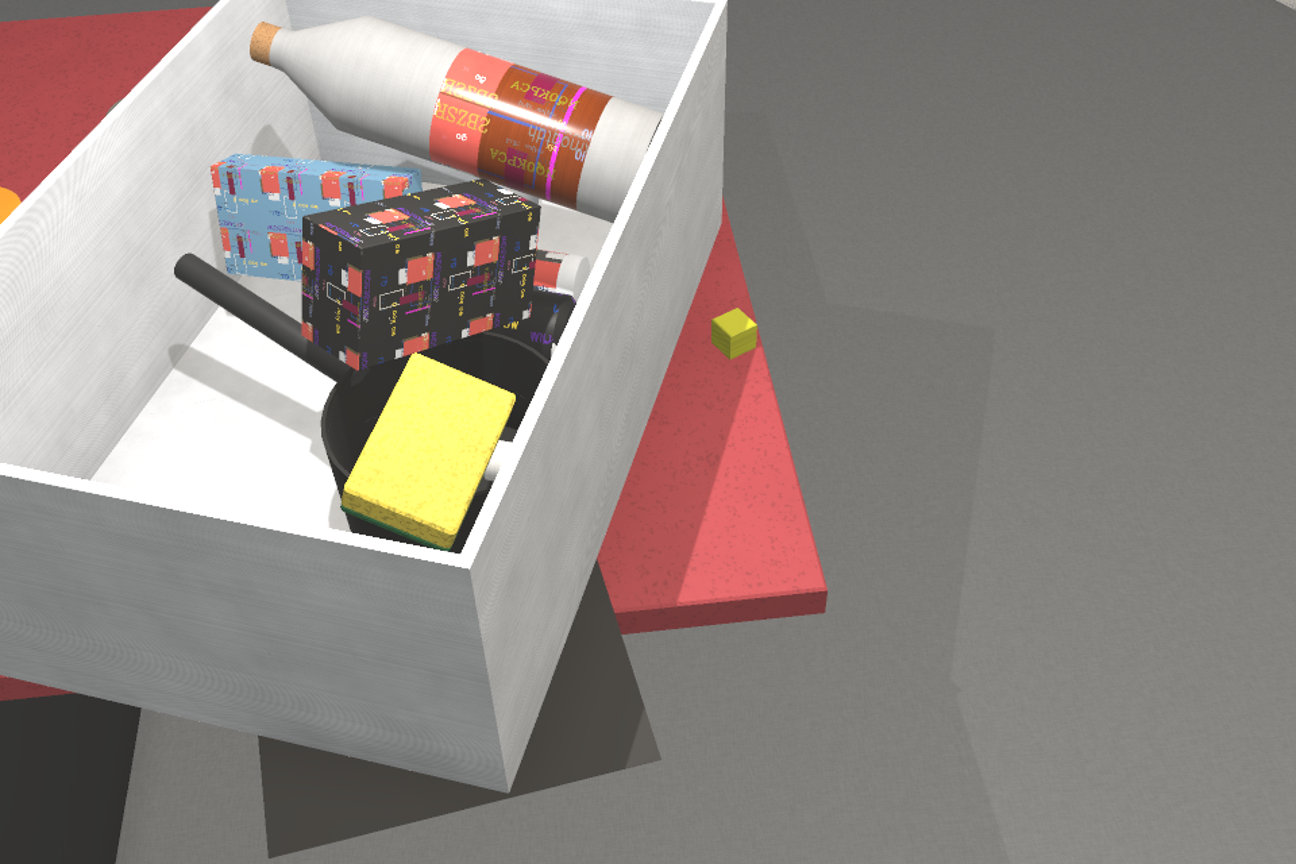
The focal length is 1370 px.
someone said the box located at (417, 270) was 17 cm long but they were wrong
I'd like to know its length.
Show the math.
Distance from the camera ≈ 96.5 cm
Opposite edges: (302, 298), (536, 250)
Span in the image = √((536 - 302)² + (298 - 250)²) = 239 px
Actual span = distance from the camera × span in the image / focal length = 96.5 × 239 / 1370 = 16.8 cm
